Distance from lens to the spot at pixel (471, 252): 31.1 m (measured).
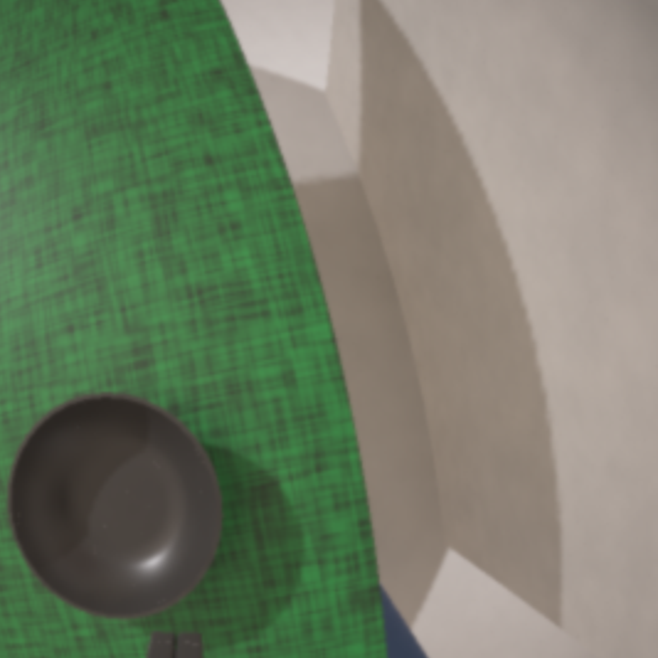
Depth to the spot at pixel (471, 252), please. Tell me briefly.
That 31.1 m doesn't fit this picture. I'd estimate 31.1 in.
